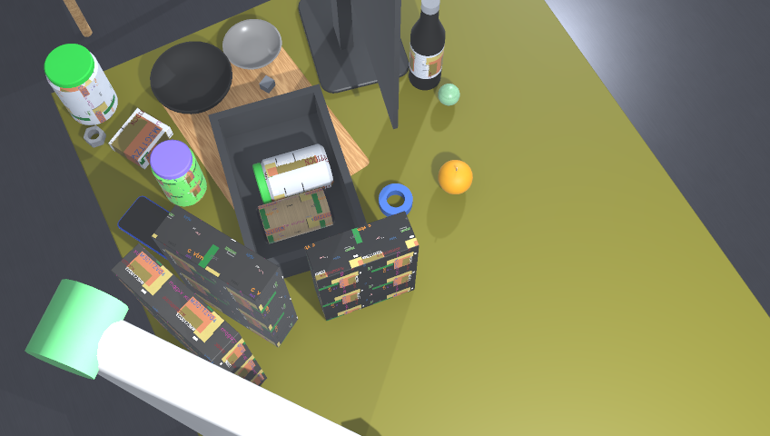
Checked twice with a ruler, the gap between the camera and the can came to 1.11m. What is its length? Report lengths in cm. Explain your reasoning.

Depth = 111.0 cm, as given
Opposite edges: (261, 225), (330, 205)
Apparent span = sqrt((330 - 261)^2 + (225 - 205)^2) = 72 px
Focal length ≈ 860 px
Actual span = depth * apparent span / focal length = 111.0 * 72 / 860 = 9.3 cm
